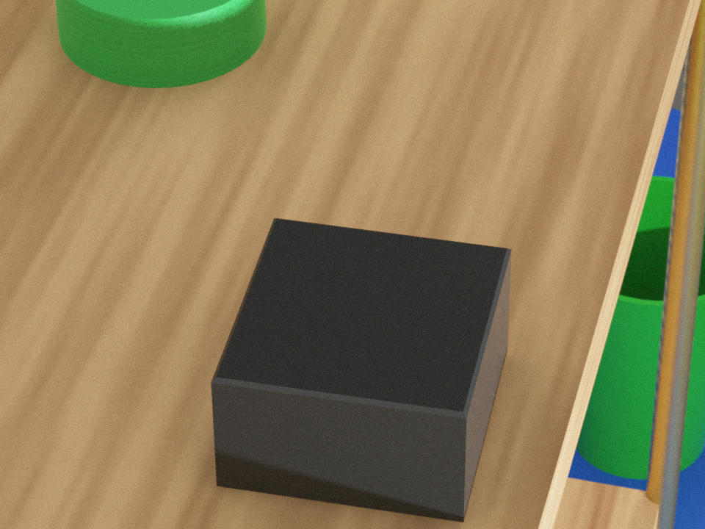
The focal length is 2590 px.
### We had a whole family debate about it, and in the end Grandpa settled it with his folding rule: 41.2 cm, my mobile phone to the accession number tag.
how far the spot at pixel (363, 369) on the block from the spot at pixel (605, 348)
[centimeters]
60.4 cm

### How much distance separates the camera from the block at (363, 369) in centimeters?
47.7 cm

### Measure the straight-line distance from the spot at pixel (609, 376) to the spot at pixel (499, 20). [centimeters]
48.6 cm

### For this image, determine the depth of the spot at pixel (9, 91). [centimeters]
59.3 cm

